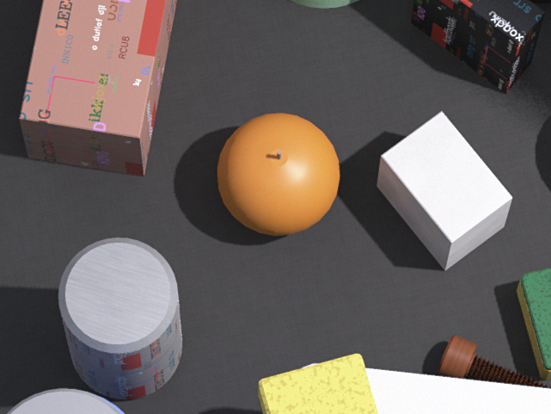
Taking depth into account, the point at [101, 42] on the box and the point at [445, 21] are 0.2 metres apart.
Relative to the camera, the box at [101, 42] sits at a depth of 1.8 metres.
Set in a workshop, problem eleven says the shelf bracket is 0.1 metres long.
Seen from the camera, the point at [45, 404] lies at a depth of 1.6 metres.
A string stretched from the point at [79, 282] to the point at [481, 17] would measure 0.3 metres.
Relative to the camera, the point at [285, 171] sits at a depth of 1.8 metres.
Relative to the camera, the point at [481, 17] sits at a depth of 1.8 metres.
